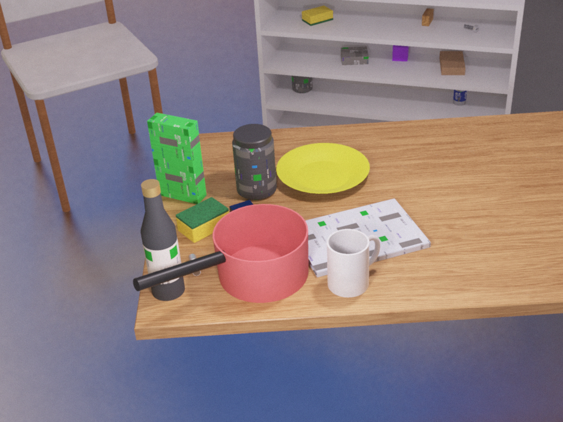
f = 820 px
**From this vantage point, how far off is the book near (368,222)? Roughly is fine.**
1.6 metres

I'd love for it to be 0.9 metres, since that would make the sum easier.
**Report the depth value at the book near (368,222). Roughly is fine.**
1.6 metres

